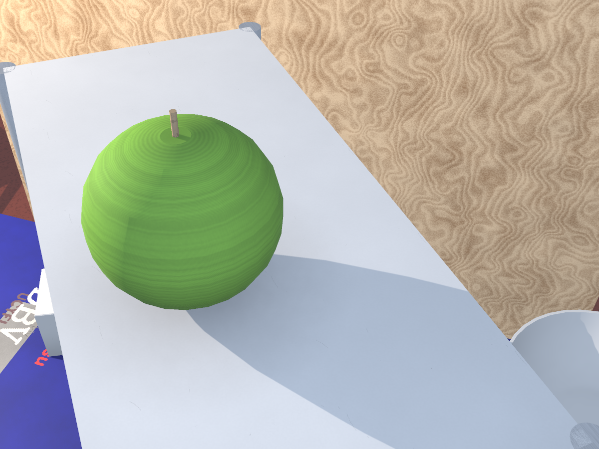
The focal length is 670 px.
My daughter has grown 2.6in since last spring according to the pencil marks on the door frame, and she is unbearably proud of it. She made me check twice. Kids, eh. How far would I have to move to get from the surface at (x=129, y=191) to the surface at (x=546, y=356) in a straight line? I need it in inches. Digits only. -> 22.2
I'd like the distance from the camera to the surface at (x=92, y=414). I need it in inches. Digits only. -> 9.2
